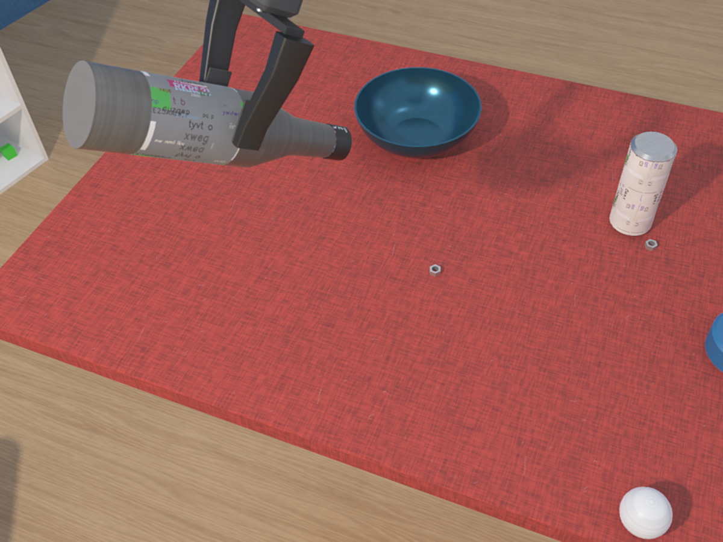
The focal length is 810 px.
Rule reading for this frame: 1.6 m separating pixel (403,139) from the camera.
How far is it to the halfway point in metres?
0.8 m

